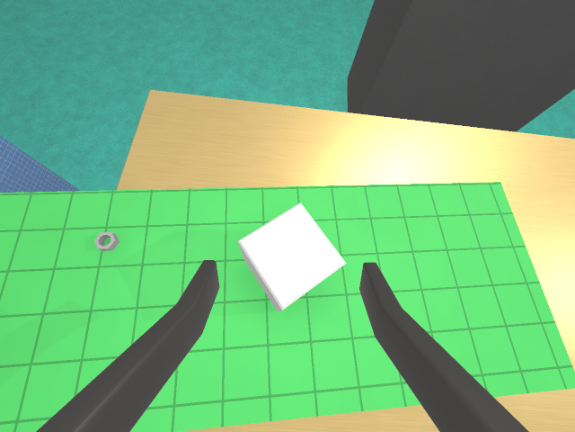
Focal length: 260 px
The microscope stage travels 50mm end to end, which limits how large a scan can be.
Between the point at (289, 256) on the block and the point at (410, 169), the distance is 211mm.
